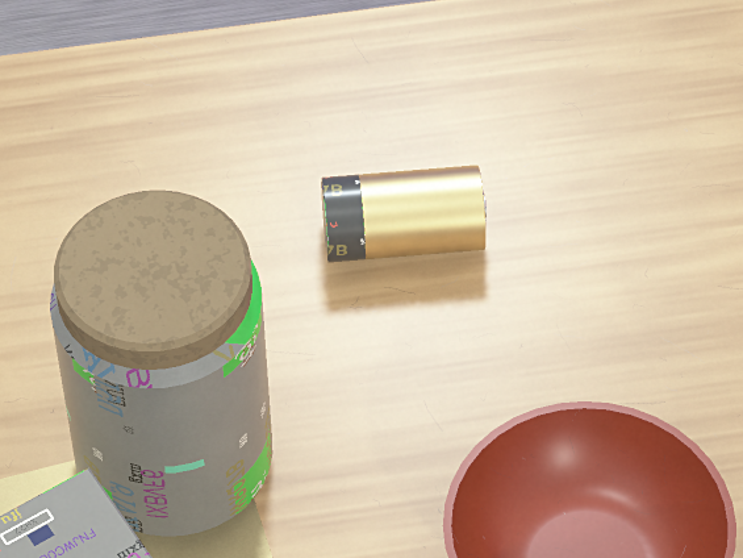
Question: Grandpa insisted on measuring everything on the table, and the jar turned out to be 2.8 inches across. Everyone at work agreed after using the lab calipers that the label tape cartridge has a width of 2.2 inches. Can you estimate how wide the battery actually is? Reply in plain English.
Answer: In reality, the battery is 1.3 inches wide.

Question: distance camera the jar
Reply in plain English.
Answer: The jar has a depth from the camera of 41.8 inches.

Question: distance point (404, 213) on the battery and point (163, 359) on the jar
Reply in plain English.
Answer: Taking depth into account, point (404, 213) on the battery and point (163, 359) on the jar are 6.8 inches apart.

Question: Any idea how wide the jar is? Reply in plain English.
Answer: The width across the jar works out to 2.8 inches.

